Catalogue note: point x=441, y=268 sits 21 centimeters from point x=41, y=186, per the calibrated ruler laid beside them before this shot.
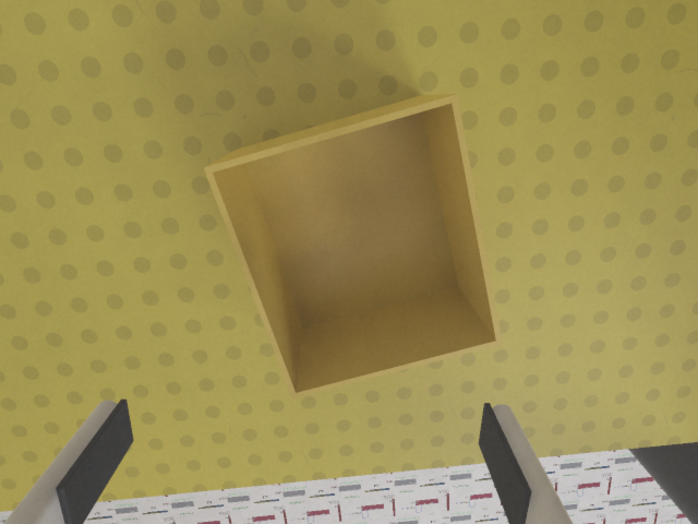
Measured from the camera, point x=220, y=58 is 21.3 centimeters away.
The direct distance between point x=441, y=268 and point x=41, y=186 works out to 21 centimeters.
